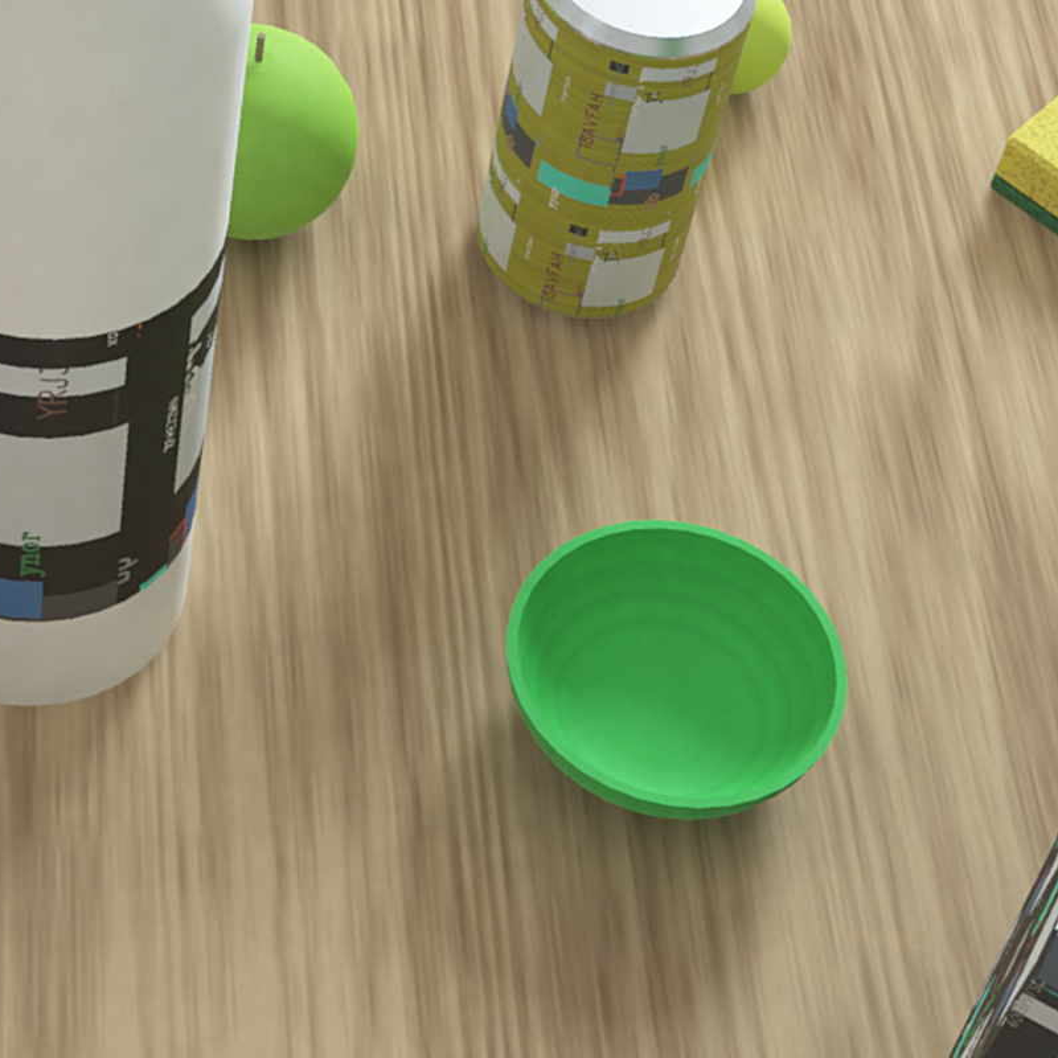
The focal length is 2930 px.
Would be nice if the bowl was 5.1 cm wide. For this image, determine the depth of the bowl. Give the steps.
Physical span ~ 9.6 cm
Edge pixels: (508, 669), (845, 669)
Span in the image = 845 - 508 = 337 px
Distance from the camera = focal length * physical span / span in the image = 2930 * 9.6 / 337 = 83.5 cm
